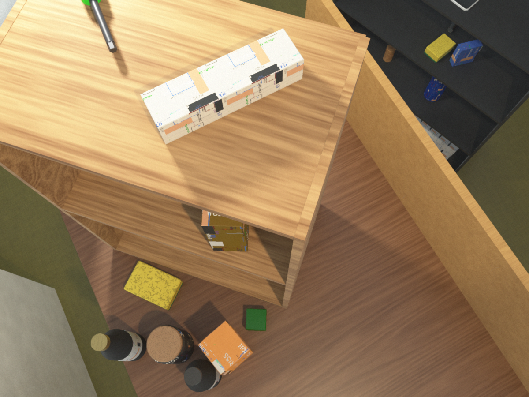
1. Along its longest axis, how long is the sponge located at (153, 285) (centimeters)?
11.6
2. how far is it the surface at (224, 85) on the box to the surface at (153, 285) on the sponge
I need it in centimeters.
69.6
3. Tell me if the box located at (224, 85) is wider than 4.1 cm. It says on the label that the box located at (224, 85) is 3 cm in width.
no
